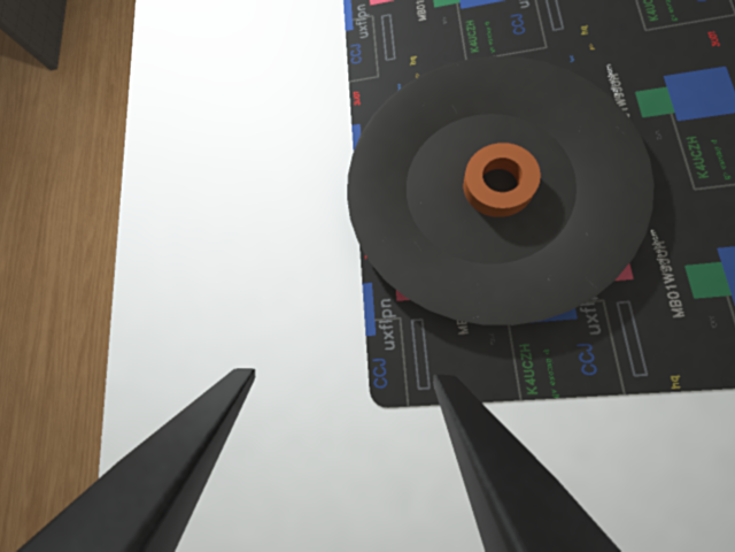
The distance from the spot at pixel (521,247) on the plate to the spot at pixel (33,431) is 1.709 metres.
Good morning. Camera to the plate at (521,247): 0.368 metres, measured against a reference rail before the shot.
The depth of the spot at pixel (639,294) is 0.349 metres.
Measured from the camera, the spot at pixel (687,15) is 0.408 metres away.
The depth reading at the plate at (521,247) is 0.368 metres.
